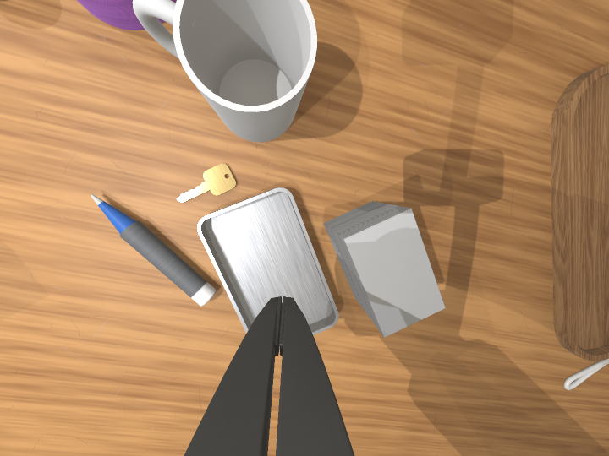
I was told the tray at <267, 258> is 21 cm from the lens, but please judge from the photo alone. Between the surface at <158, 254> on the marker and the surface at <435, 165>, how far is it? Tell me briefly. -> Around 26 cm, point to point.
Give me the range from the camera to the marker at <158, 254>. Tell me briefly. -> I'd estimate 21.7 cm.
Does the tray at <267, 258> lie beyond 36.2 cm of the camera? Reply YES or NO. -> NO
